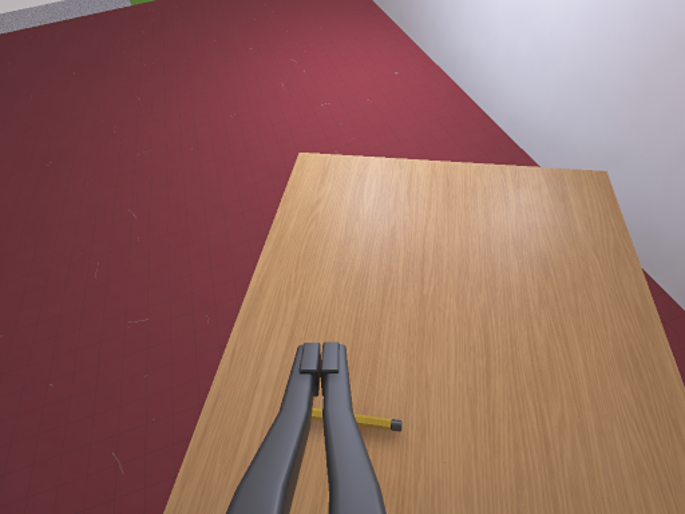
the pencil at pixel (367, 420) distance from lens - 28.7 cm
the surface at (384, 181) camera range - 45.9 cm
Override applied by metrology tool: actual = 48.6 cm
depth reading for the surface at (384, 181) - 48.6 cm
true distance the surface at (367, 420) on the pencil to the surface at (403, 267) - 18.4 cm
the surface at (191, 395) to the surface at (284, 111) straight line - 50.8 cm
